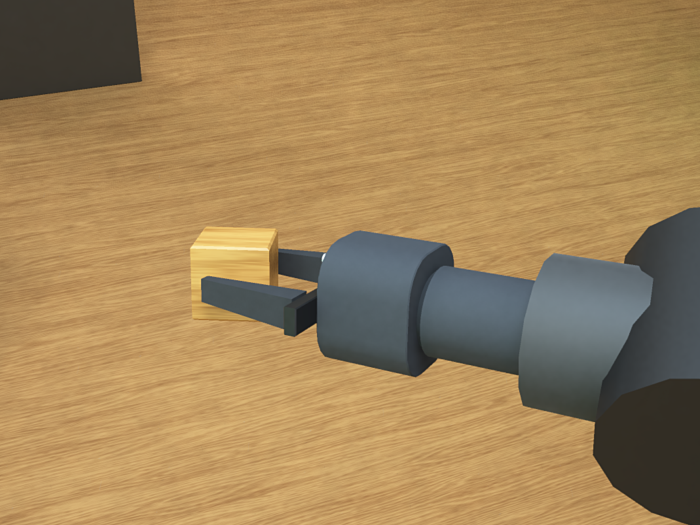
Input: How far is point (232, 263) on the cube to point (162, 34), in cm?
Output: 214.2 cm.
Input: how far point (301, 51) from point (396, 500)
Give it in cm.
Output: 133.3 cm.
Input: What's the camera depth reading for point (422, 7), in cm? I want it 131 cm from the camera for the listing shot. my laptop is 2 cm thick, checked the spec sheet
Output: 263.5 cm.
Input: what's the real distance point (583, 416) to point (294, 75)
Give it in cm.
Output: 207 cm.
